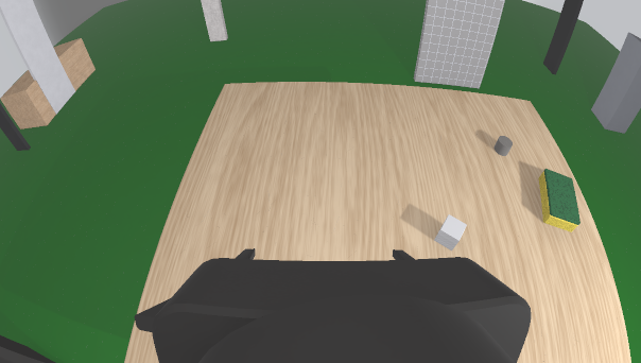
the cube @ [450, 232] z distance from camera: 38.1 cm
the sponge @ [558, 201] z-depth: 41 cm
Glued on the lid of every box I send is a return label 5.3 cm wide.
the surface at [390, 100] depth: 61.1 cm
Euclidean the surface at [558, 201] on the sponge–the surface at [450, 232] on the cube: 23.3 cm
